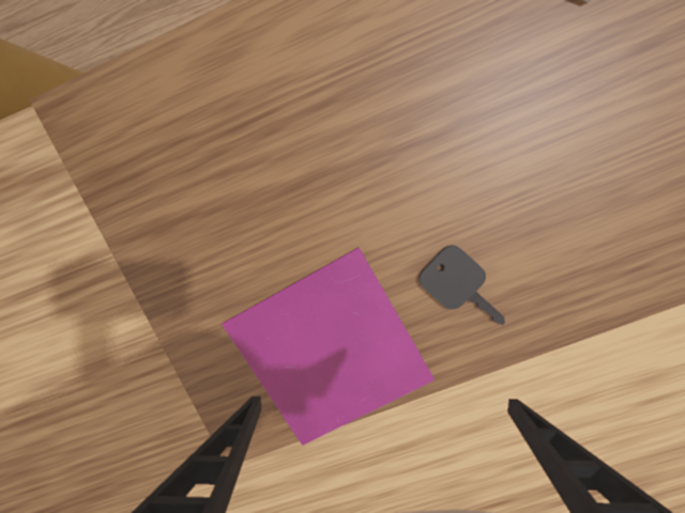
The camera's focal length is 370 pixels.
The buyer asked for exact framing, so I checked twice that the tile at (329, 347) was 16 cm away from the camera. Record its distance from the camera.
16 cm.

